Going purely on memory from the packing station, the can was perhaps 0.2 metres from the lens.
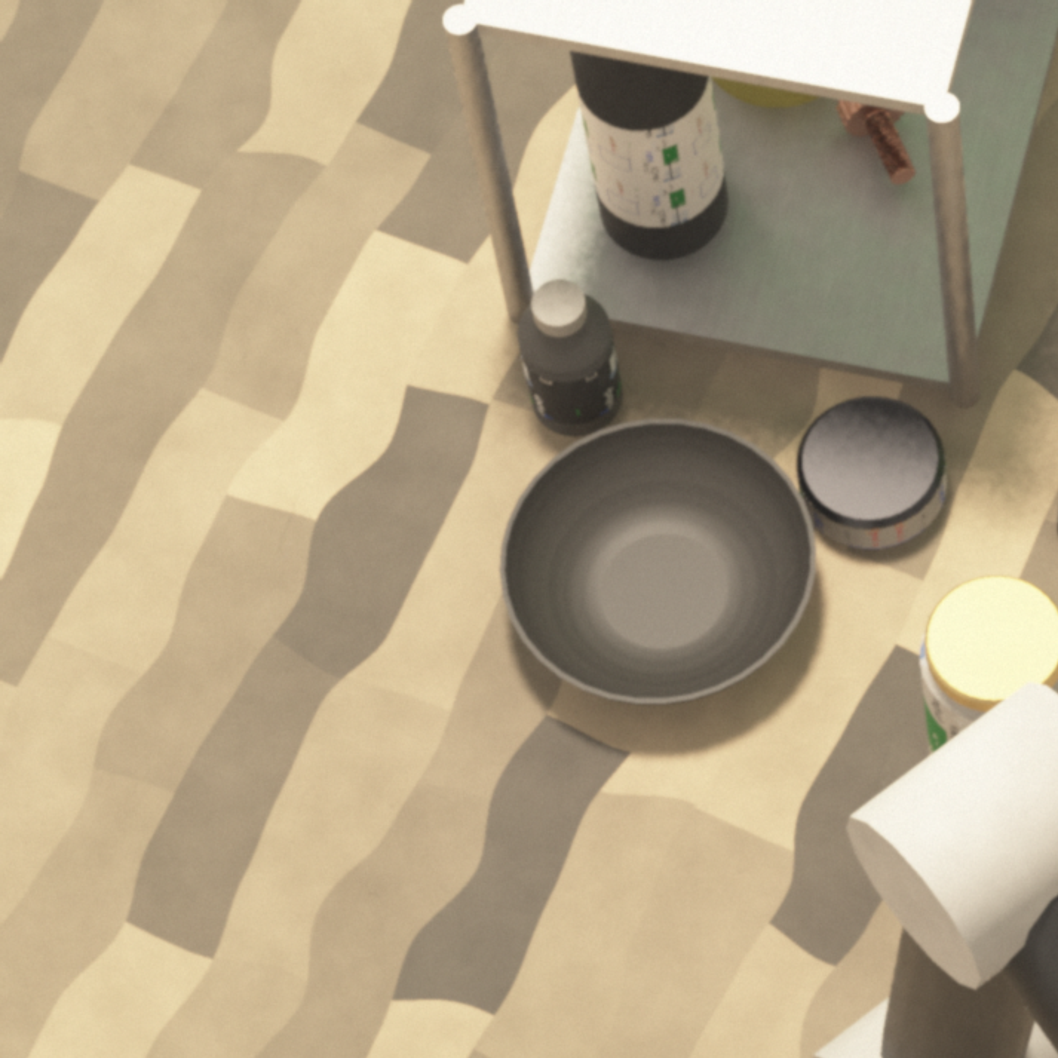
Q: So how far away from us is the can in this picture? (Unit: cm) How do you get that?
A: Actual span ≈ 8.4 cm
Edge pixels: (797, 479), (945, 466)
Span in pixels = √((945 - 797)² + (479 - 466)²) = 149 px
Focal length ≈ 6110 px
Depth = focal length × actual span / span in pixels = 6110 × 8.4 / 149 = 344.5 cm
